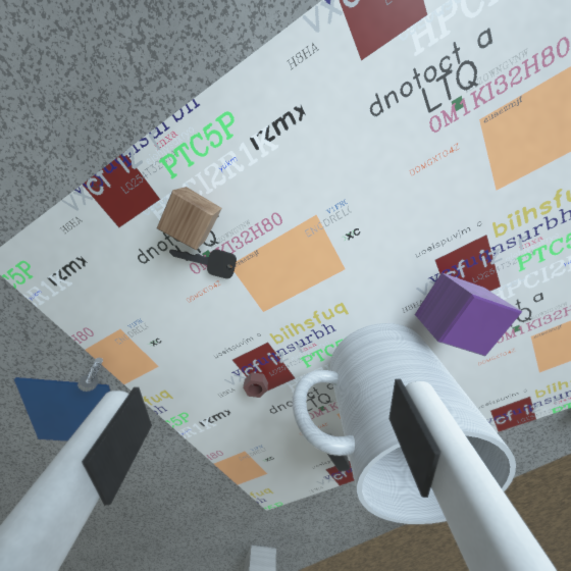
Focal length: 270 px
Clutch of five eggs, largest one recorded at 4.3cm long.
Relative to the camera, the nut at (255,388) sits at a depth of 24.7cm.
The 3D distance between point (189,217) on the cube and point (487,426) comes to 20.4cm.
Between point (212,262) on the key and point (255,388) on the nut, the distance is 12.7cm.
